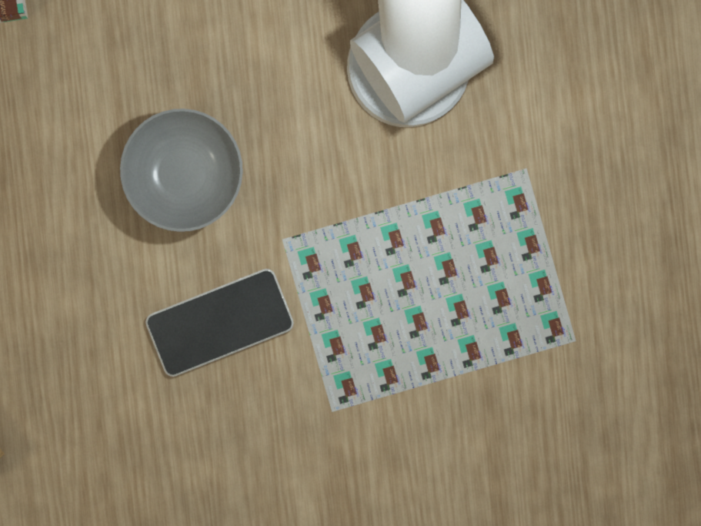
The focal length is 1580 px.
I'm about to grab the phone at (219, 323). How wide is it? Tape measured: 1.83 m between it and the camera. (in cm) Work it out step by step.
Depth = 183.0 cm (given)
Edges: (207, 292), (231, 353)
Size in pixels = sqrt((231 - 207)**2 + (353 - 292)**2) = 66 px
Real size = depth * size in pixels / focal length = 183.0 * 66 / 1580 = 7.6 cm
